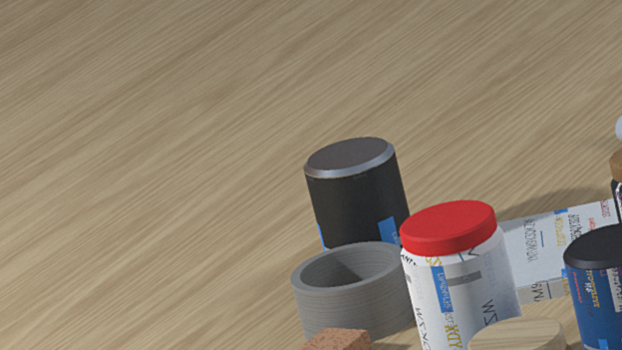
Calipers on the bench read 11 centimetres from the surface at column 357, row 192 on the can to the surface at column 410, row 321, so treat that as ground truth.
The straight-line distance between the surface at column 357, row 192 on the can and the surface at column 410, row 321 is 11 centimetres.
